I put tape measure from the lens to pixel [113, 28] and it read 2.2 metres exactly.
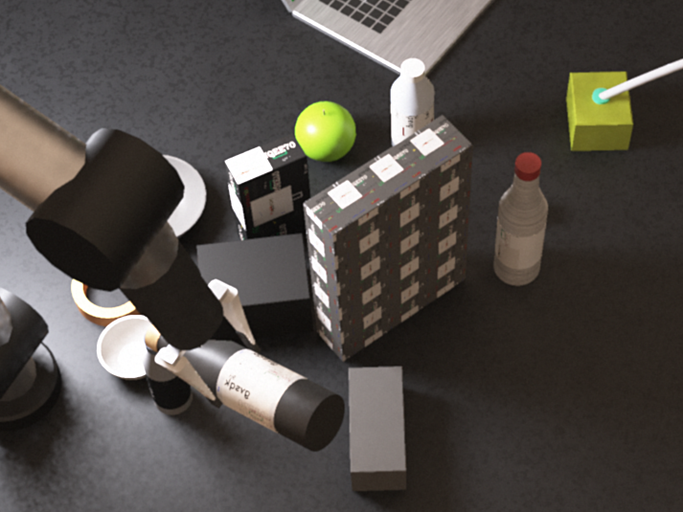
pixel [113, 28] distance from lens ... 2.2 metres
